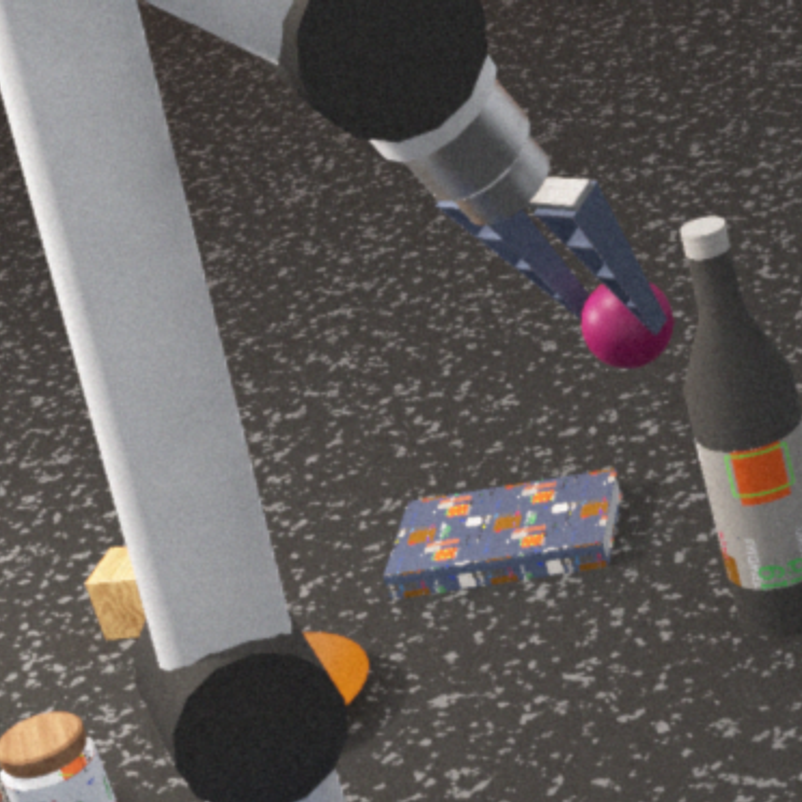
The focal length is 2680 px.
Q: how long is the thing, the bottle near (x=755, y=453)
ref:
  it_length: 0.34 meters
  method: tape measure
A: 0.34 meters.
